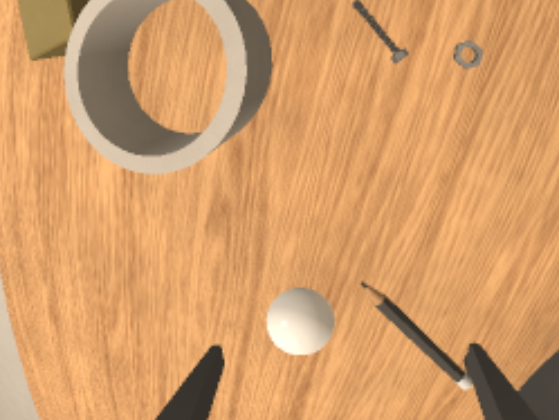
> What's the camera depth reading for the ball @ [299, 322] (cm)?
22.3
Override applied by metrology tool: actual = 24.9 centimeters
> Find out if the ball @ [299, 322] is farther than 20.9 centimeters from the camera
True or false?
True.
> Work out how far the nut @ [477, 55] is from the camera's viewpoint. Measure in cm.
20.4
